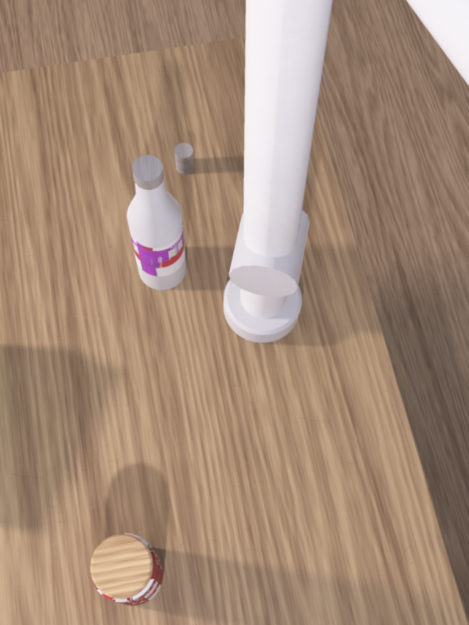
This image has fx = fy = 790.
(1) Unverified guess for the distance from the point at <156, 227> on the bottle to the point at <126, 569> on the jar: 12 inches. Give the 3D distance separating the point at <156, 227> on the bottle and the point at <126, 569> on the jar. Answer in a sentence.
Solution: The distance is about 13.7 inches.
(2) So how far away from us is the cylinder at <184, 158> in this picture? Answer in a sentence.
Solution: That's 39.7 inches.
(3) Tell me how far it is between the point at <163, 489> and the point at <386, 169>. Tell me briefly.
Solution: Estimated: 56.9 inches.
